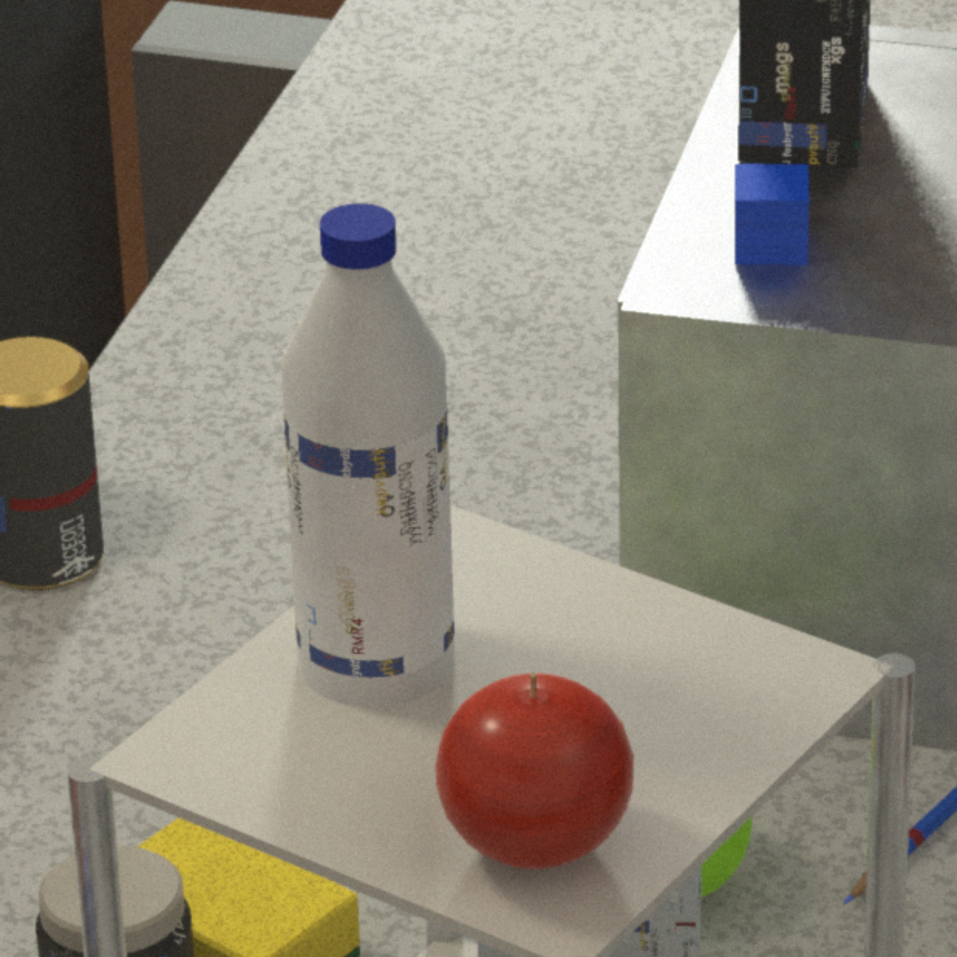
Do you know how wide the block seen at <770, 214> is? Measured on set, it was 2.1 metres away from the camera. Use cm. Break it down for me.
Distance = 210.0 cm, as given
Edges: (735, 214), (807, 214)
Apparent size = 807 − 735 = 72 px
Focal length ≈ 4360 px
Real size = distance × apparent size / focal length = 210.0 × 72 / 4360 = 3.5 cm
